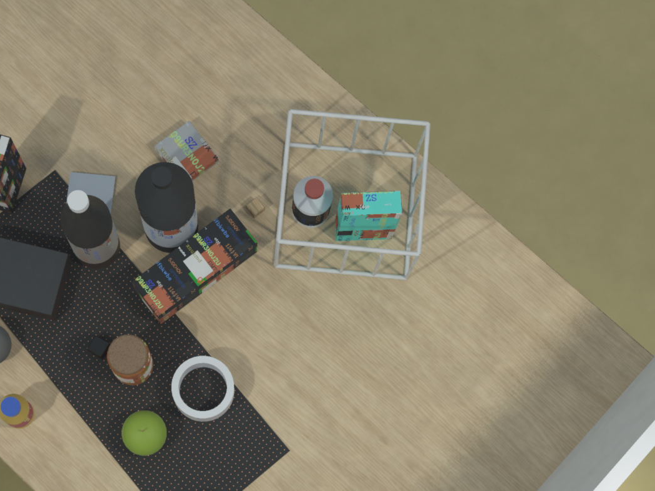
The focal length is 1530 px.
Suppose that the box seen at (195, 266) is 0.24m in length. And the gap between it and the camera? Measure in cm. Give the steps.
Real span ~ 24.0 cm (your figure)
Edges: (144, 303), (245, 228)
Span in the image = sqrt((245 - 144)**2 + (303 - 228)**2) = 126 px
Distance = focal length * real span / span in the image = 1530 * 24.0 / 126 = 291.4 cm
